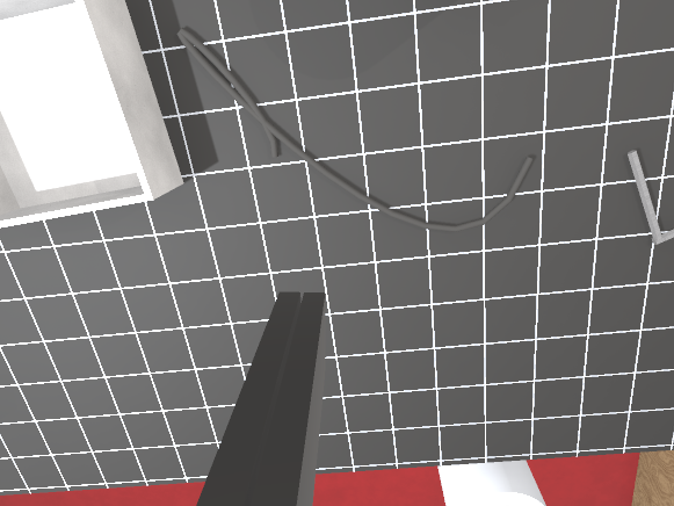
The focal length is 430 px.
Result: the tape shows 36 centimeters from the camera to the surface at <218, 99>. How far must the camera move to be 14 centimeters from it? 22 centimeters
